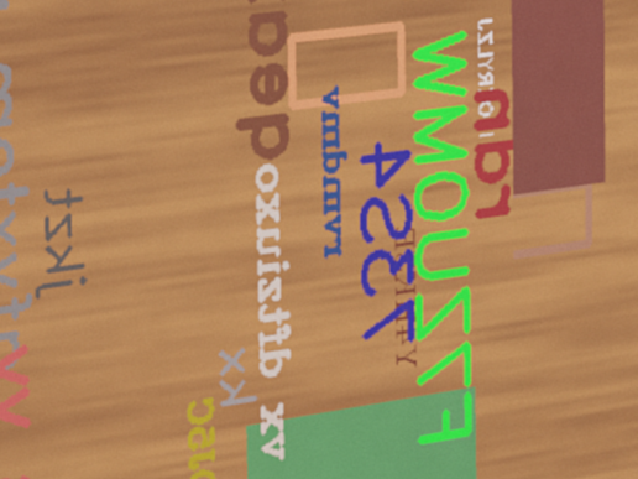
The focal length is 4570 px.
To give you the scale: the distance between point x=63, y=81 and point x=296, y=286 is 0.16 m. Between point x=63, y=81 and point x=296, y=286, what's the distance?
0.16 m
